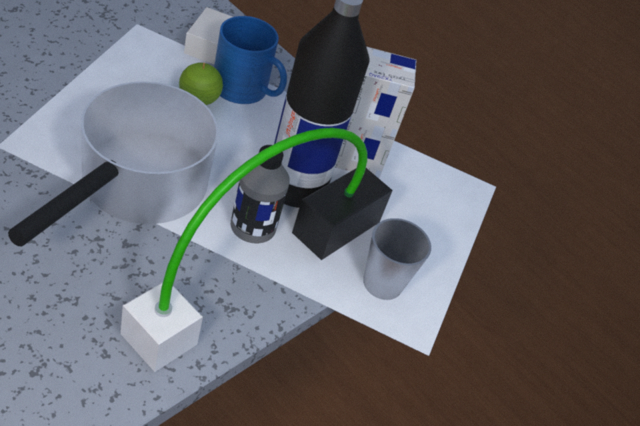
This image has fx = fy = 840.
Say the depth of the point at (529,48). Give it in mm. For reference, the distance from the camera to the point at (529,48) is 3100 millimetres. 3100
